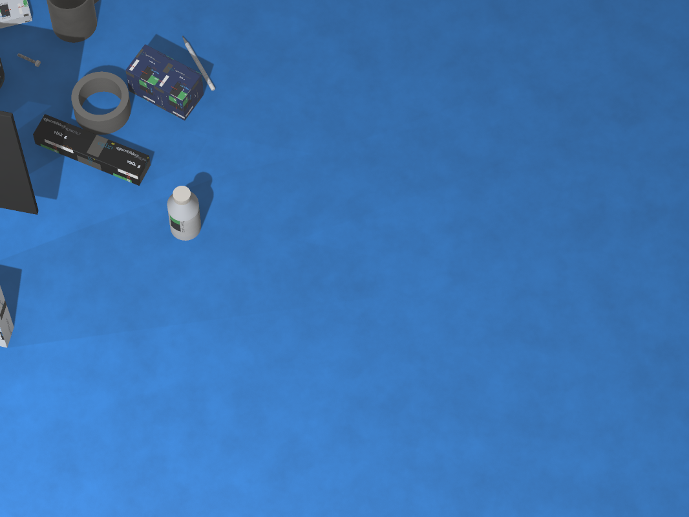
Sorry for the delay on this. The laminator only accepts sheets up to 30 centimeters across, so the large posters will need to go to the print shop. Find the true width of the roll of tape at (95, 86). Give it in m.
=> 0.1
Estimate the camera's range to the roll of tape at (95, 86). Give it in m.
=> 3.46
